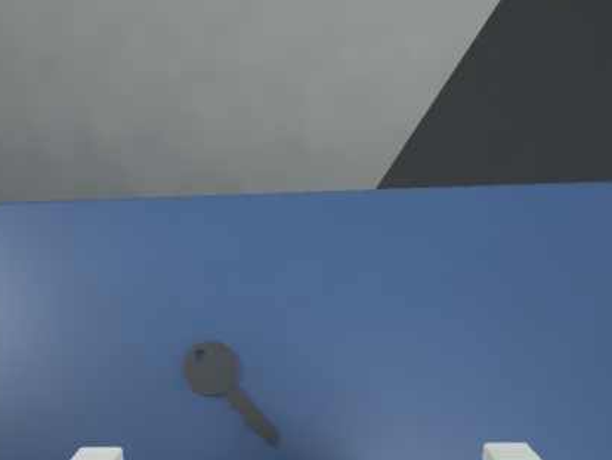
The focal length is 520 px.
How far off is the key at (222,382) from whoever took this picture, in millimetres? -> That's 185 millimeters.
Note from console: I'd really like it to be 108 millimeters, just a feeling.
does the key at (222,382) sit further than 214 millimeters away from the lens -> No.
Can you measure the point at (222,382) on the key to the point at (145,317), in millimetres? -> Straight line: 38 millimeters.
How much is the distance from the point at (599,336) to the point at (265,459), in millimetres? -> approx 146 millimeters
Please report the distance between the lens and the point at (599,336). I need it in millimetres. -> The point at (599,336) sits about 220 millimeters away.
